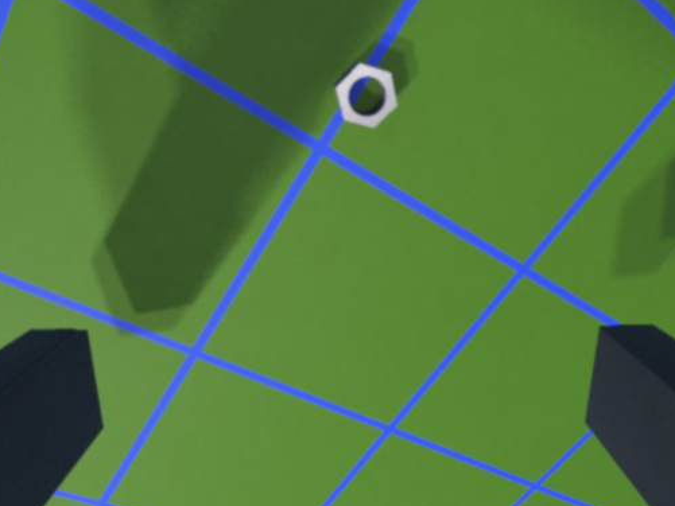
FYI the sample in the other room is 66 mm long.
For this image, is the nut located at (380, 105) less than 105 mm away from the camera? Yes.
